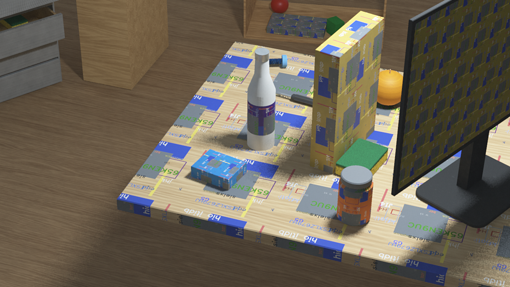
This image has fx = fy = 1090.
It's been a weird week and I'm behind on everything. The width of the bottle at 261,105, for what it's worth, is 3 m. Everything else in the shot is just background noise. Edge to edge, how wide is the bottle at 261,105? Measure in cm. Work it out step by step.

3 m can't be right, so I'll go by the picture.
Distance from the camera ~ 229.6 cm
Edge pixels: (247, 99), (275, 99)
Span in the image = 275 - 247 = 28 px
Actual span = distance from the camera * span in the image / focal length = 229.6 * 28 / 1090 = 5.9 cm
